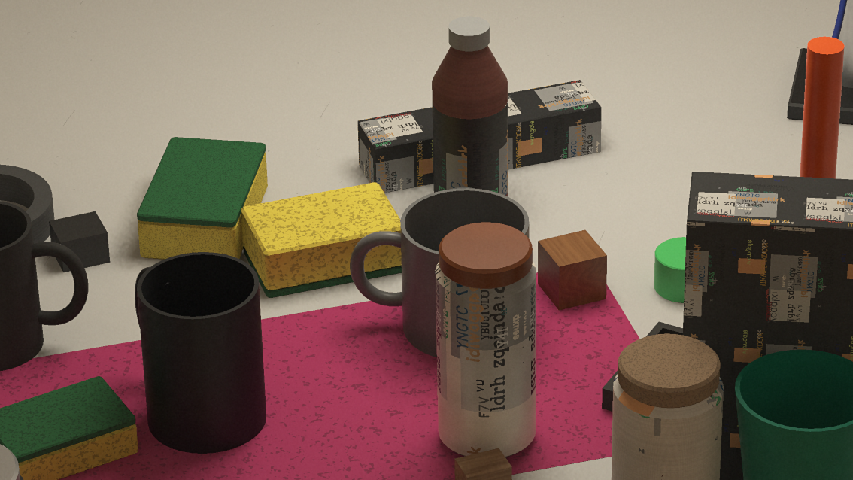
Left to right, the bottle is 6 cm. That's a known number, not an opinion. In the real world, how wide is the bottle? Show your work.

Real size ≈ 6.0 cm (from the question)
Answer: 6.0 cm
